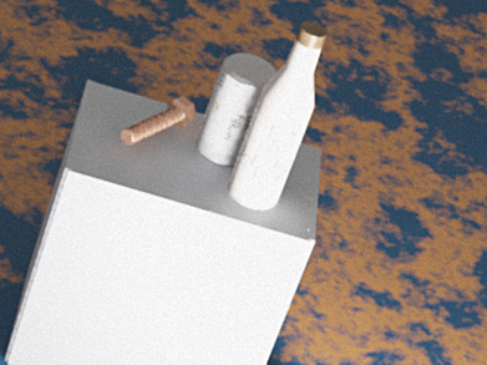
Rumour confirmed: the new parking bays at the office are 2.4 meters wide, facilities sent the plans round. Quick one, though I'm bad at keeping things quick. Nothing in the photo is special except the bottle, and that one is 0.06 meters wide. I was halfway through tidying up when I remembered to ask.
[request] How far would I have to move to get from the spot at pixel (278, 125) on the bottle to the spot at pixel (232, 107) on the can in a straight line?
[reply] Approximately 0.09 meters.
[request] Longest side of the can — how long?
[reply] Approximately 0.14 meters.
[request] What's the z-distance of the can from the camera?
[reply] Approximately 2.47 meters.
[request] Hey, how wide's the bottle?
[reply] 0.06 meters.
